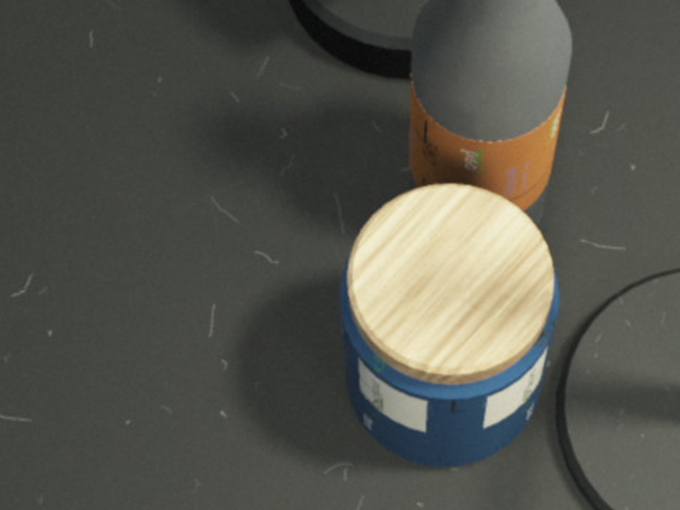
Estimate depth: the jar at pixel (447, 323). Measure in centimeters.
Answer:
66.6 cm.
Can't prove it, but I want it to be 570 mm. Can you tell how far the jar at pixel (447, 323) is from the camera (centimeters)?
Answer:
66.6 cm.
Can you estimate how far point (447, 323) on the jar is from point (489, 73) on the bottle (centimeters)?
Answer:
9.2 cm.
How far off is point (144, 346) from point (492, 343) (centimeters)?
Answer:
18.8 cm.
